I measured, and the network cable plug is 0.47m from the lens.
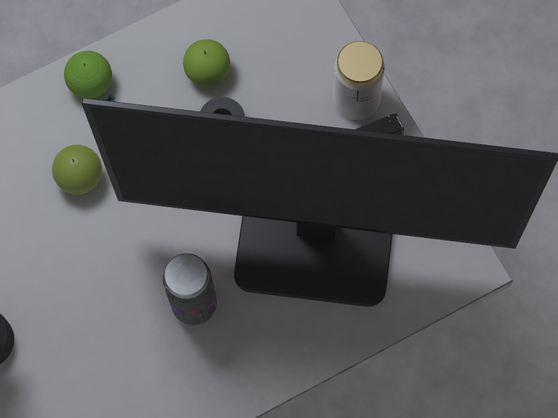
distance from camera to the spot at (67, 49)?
2.94m
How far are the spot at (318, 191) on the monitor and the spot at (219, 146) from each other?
0.17m
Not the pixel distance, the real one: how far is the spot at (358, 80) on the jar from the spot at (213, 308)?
0.38m
